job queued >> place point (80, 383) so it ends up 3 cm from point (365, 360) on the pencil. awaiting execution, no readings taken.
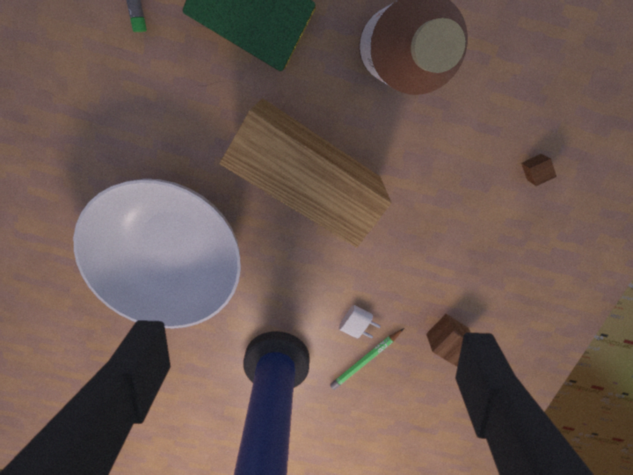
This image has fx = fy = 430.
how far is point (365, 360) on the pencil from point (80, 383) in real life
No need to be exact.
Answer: ~41 cm
